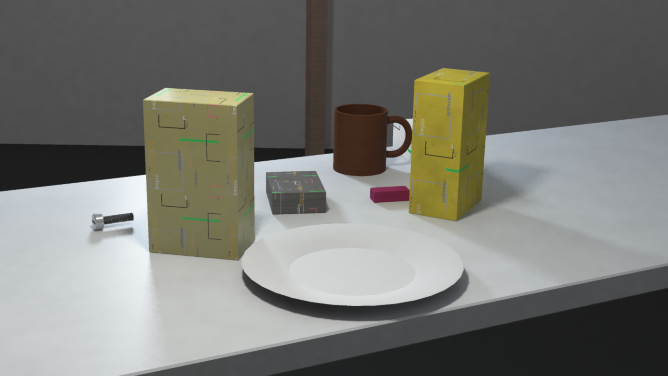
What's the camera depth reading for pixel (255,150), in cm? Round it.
419cm
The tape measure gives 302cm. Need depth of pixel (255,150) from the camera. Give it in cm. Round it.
302cm
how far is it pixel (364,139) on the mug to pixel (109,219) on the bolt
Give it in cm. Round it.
27cm
